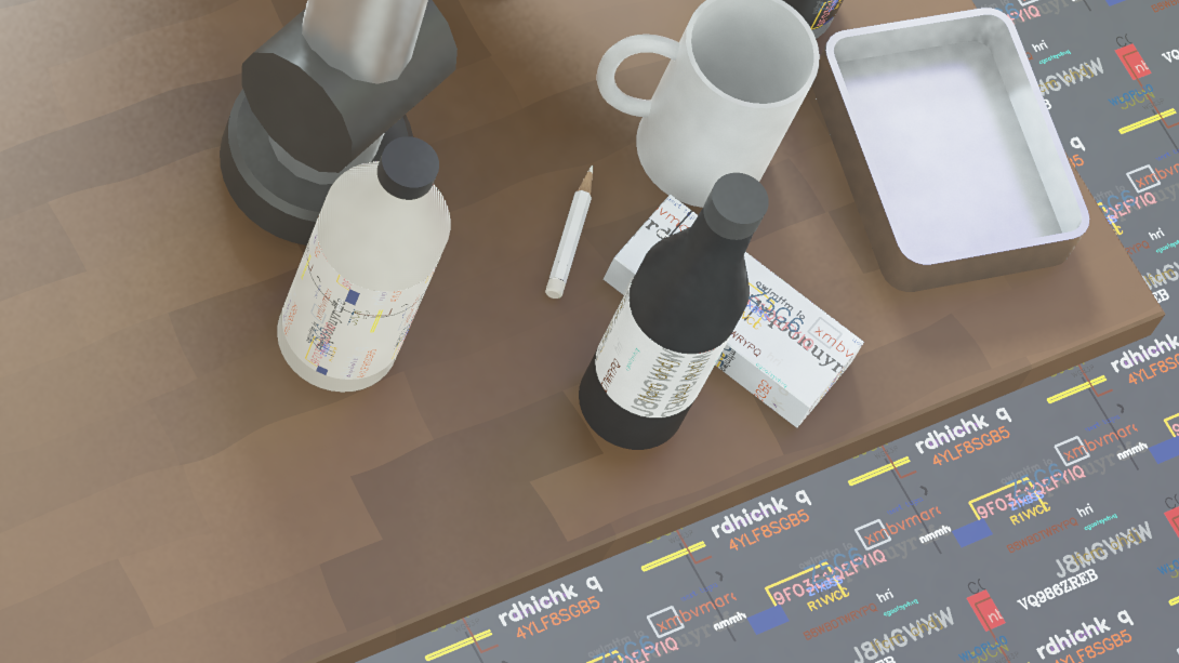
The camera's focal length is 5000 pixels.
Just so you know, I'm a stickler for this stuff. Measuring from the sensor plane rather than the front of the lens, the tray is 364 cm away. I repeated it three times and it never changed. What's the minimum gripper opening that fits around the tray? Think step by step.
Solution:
Depth = 364.0 cm (as stated)
Endpoints: (849, 185), (1047, 111)
Apparent span = √((1047 − 849)² + (185 − 111)²) = 211 px
Physical span = depth × apparent span / focal length = 364.0 × 211 / 5000 = 15.4 cm
